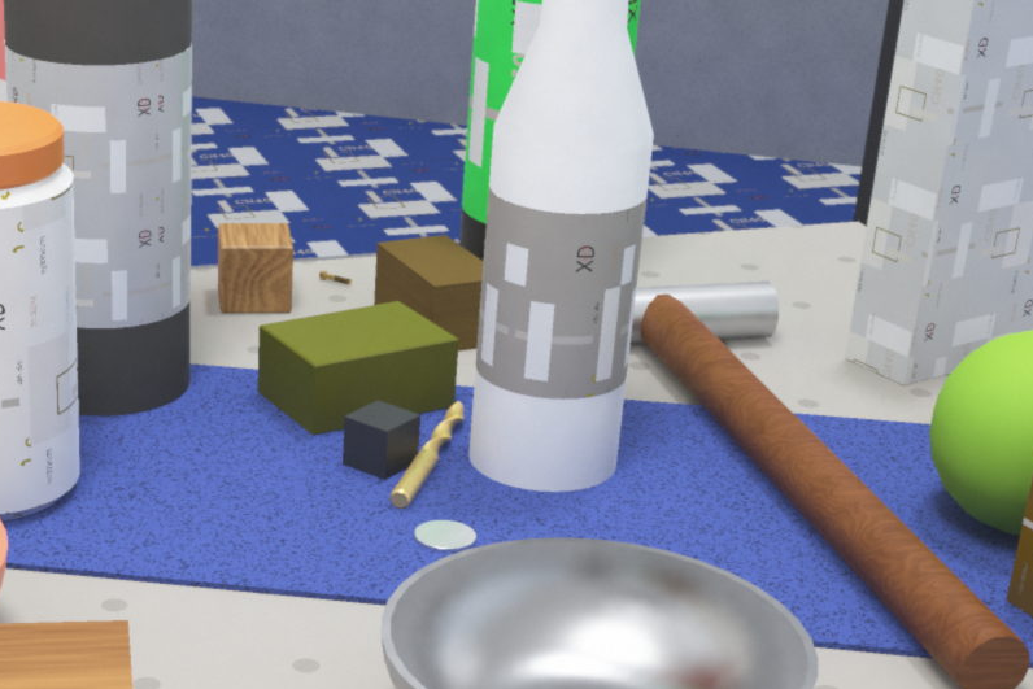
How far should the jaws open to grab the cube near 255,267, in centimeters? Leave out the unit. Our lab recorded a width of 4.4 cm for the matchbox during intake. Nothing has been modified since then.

3.5

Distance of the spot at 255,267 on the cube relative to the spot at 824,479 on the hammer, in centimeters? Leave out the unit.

31.1

